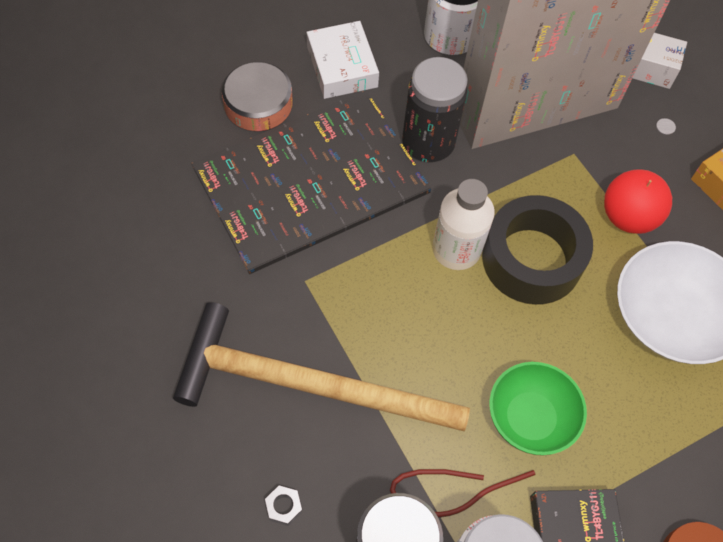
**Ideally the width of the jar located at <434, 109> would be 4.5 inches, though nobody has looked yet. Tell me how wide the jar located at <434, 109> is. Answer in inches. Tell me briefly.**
Roughly 2.4 inches.

